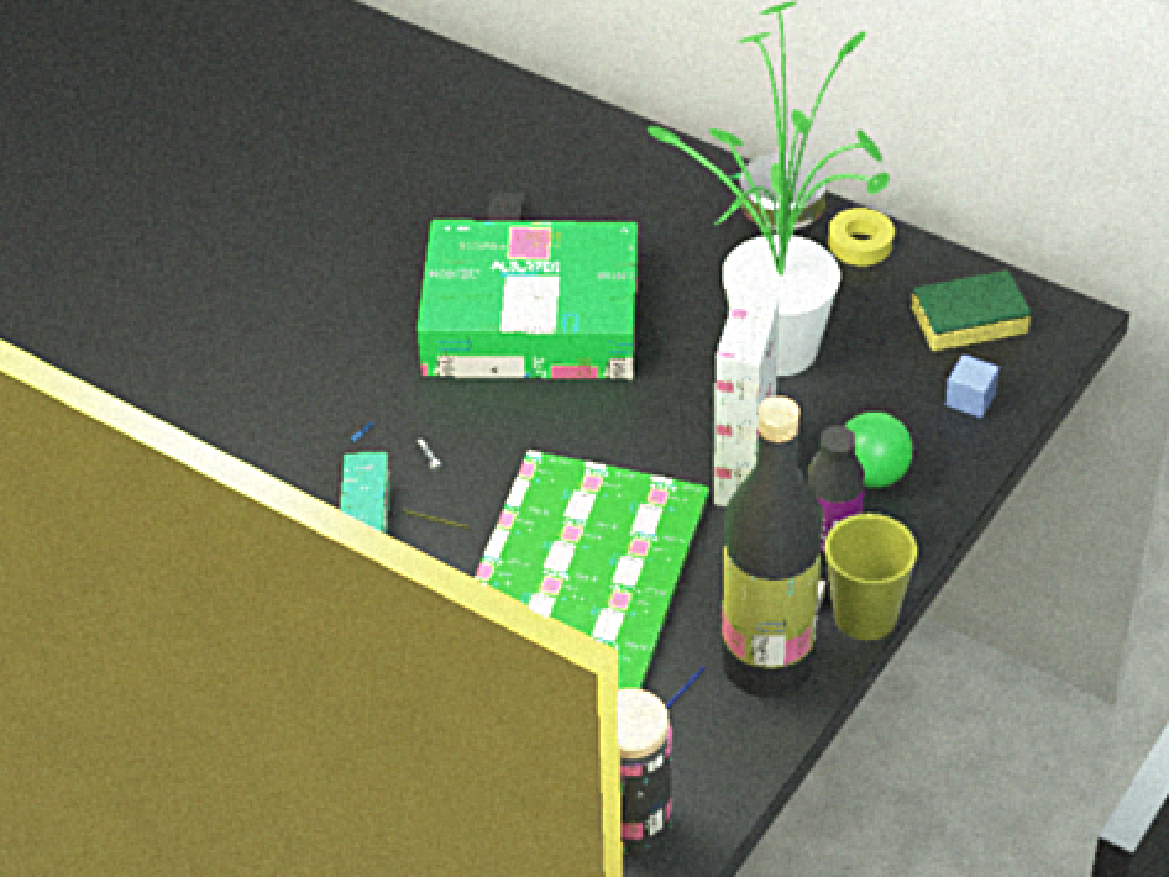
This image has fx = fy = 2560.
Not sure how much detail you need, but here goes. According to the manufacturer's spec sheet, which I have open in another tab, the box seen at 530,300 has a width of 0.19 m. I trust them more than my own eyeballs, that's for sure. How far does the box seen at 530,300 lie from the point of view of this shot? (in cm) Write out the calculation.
Physical size ≈ 19.0 cm, as given
Endpoints: (423, 300), (633, 300)
Size in the image = 633 − 423 = 210 px
Distance from the camera = focal length × physical size ÷ size in the image = 2560 × 19.0 ÷ 210 = 231.6 cm
